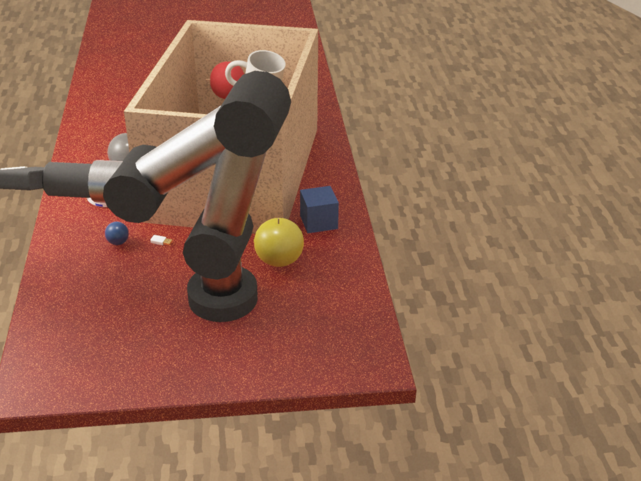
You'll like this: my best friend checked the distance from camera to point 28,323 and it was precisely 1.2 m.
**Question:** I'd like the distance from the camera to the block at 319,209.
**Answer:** That's 1.4 m.

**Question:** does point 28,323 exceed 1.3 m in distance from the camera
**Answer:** No

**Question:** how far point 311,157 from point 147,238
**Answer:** Straight line: 0.4 m.

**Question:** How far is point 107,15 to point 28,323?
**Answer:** 1.1 m

